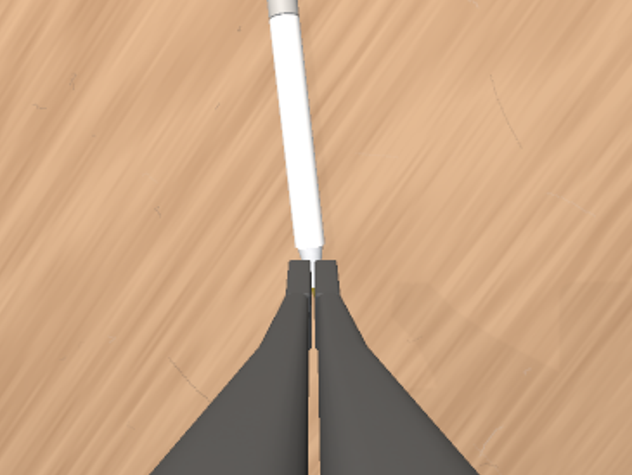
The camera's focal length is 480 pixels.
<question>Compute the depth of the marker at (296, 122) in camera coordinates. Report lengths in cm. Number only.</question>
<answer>21</answer>
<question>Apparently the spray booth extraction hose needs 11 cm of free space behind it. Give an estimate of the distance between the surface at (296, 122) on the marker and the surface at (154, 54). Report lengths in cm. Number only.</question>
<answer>7.9</answer>
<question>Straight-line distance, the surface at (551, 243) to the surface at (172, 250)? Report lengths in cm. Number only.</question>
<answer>18</answer>
